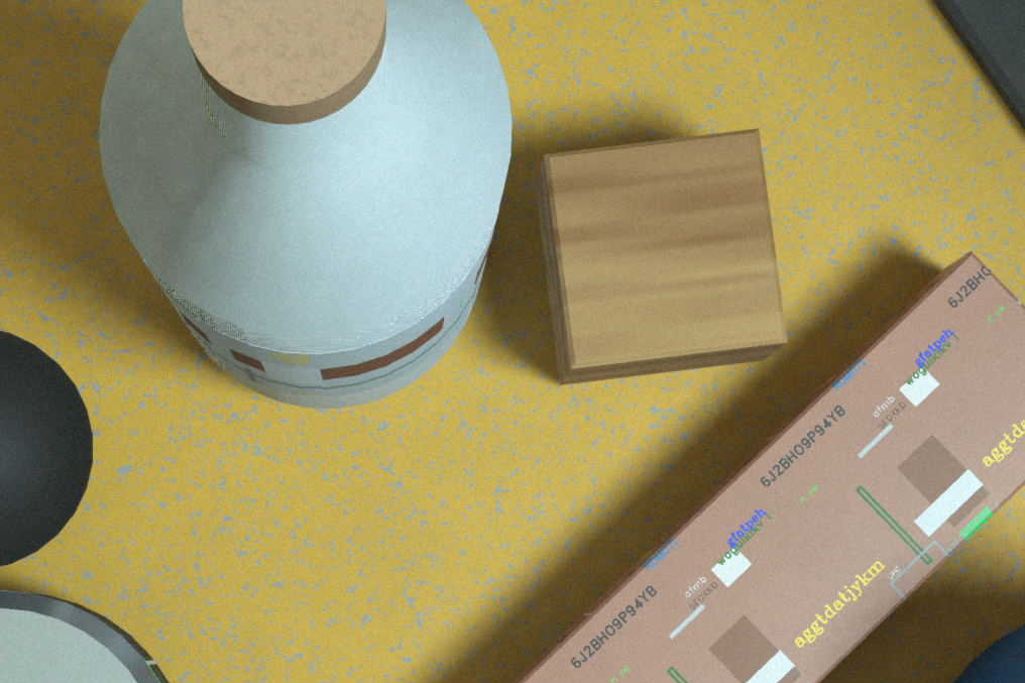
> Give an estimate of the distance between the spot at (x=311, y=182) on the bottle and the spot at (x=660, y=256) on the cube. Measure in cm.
20 centimeters
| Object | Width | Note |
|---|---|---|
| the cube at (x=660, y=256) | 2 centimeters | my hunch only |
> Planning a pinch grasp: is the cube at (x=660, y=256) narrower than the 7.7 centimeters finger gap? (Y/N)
Y
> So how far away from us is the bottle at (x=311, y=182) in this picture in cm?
52.4 centimeters
